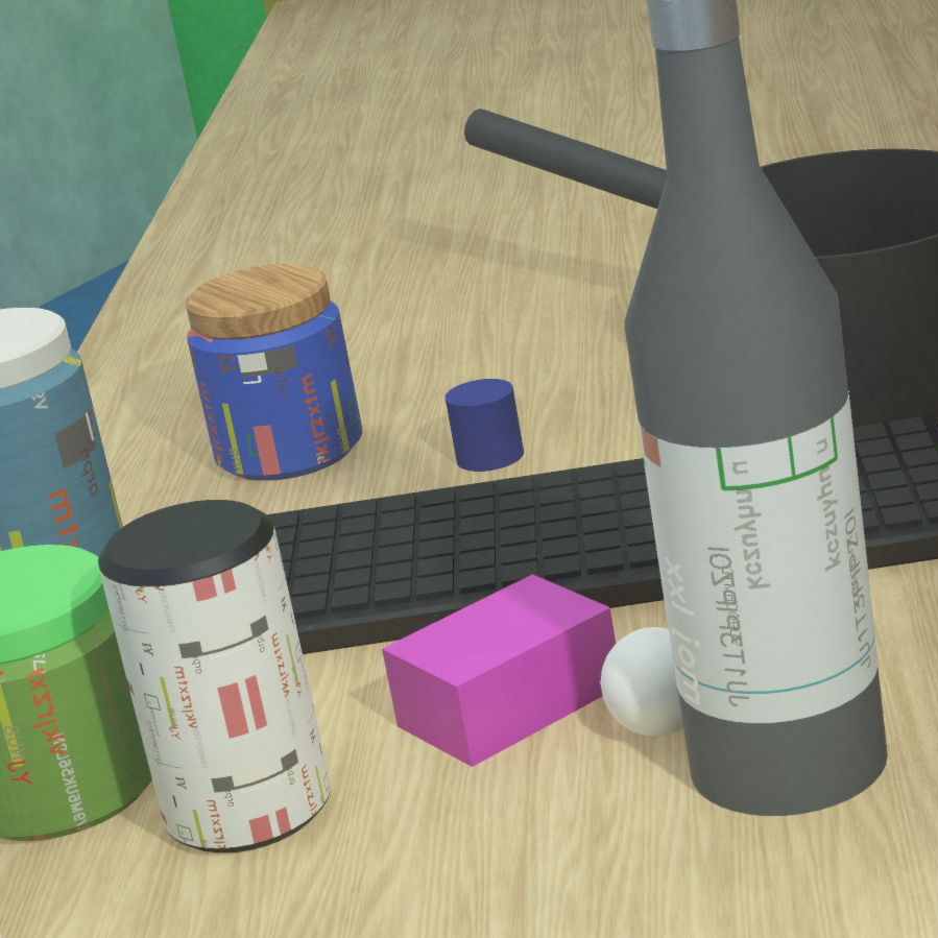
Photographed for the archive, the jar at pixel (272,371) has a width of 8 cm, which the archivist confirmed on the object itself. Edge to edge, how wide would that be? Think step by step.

Real span = 8.0 cm (as stated)
No estimate is needed, so the answer is 8.0 cm.
